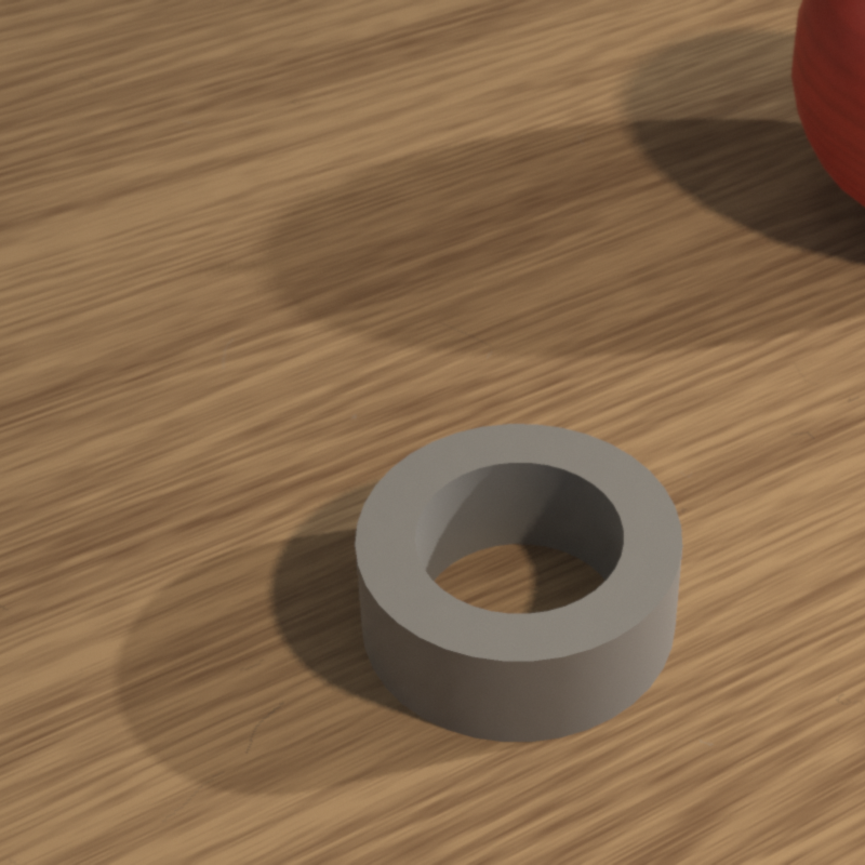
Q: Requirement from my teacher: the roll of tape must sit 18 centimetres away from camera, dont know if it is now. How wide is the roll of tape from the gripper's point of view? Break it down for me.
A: Distance from the camera ≈ 28.2 cm
Edges: (358, 582), (678, 582)
Span in the image = 678 − 358 = 320 px
Focal length ≈ 1880 px
True span = distance from the camera × span in the image / focal length = 28.2 × 320 / 1880 = 4.8 cm
